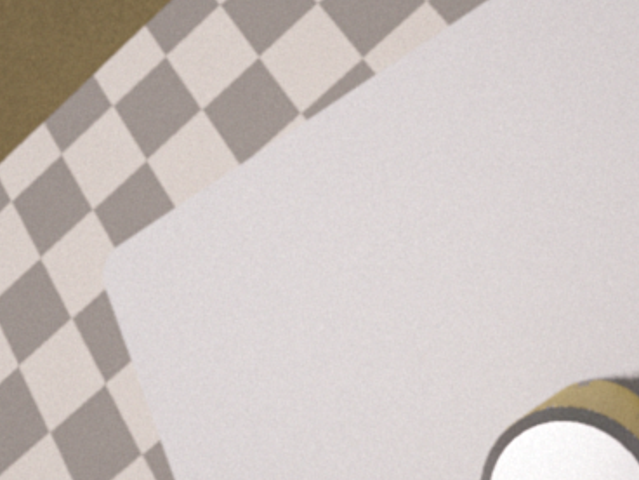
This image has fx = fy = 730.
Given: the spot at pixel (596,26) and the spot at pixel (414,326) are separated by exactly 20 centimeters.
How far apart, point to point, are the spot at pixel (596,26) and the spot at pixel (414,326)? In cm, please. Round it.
20
